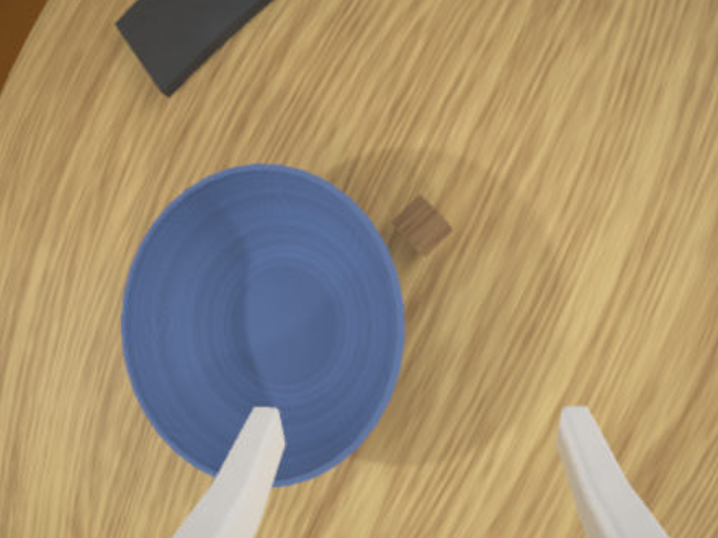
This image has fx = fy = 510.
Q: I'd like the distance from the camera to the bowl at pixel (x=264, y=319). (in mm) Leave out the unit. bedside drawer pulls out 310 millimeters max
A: 260
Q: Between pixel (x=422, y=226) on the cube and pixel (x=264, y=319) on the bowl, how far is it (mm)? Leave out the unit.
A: 96
